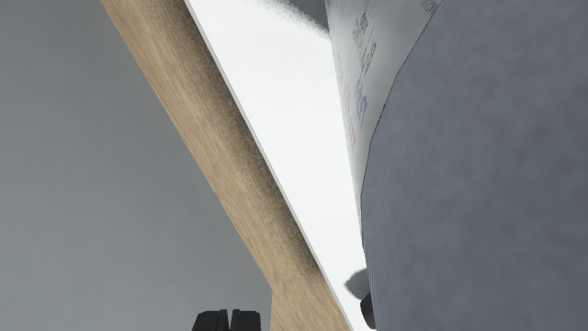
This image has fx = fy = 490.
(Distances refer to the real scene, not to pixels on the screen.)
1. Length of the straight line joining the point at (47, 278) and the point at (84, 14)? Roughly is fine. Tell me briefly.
I'd say 40 cm.
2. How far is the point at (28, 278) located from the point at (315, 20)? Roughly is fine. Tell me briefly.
It comes to 44 cm.
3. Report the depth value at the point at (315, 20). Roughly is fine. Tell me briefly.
15 cm.
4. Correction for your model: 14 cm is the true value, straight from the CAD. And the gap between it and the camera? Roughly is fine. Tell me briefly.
14 cm from the camera.
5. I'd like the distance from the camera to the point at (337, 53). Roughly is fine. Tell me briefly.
The depth is 7 cm.
